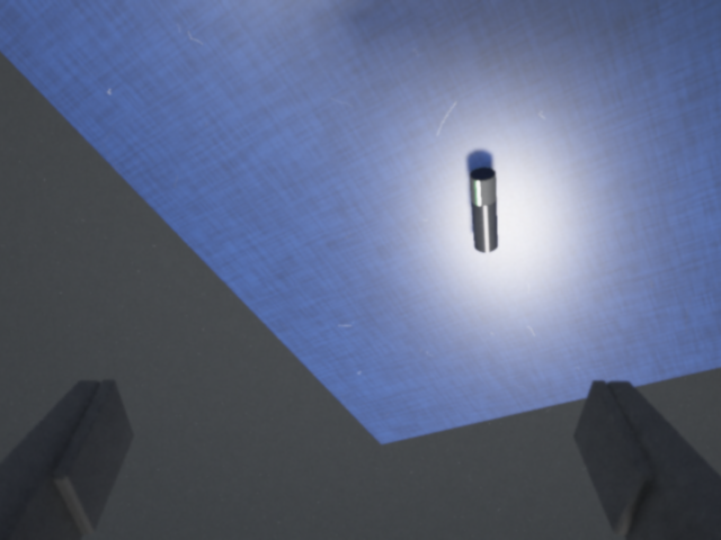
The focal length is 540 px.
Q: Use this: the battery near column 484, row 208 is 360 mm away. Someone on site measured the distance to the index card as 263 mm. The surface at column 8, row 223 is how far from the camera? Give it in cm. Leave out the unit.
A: 192.9
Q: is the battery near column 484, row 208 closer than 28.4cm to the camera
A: No.
